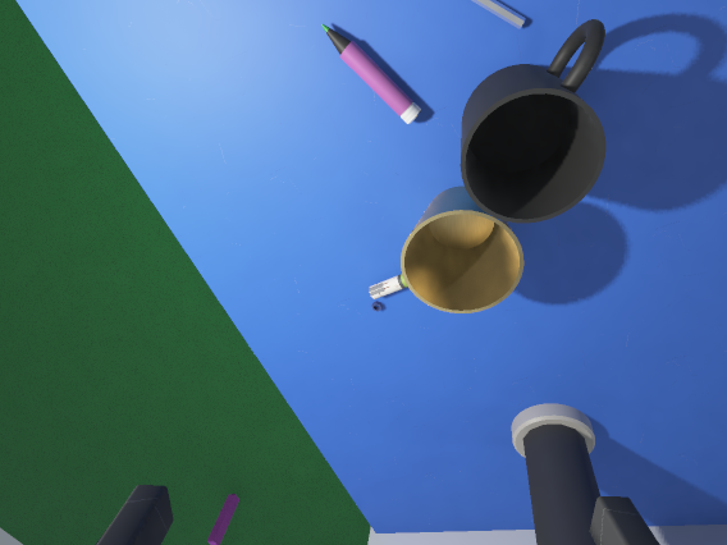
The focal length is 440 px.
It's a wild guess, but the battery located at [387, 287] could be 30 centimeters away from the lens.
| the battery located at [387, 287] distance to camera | 44 centimeters. |
